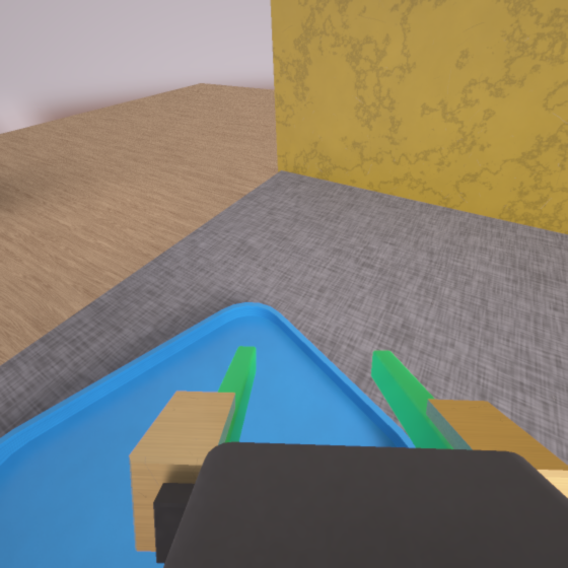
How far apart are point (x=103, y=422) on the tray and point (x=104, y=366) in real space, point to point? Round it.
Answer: Measured point to point, point (x=103, y=422) on the tray and point (x=104, y=366) are 6 centimetres apart.
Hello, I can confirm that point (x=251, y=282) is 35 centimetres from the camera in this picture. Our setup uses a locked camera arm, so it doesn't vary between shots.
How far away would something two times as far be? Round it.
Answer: Going by the figure you gave, it's 70 centimetres.
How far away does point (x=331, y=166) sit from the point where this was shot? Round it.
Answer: The depth of point (x=331, y=166) is 53 centimetres.
